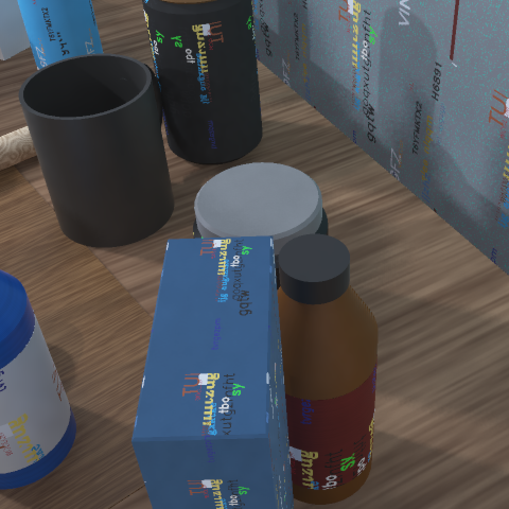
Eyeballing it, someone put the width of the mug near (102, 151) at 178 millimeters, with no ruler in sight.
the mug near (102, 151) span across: 85 millimeters
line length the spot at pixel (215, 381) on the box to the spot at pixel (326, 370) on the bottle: 108 millimeters
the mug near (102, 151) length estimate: 138 millimeters
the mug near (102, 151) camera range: 499 millimeters
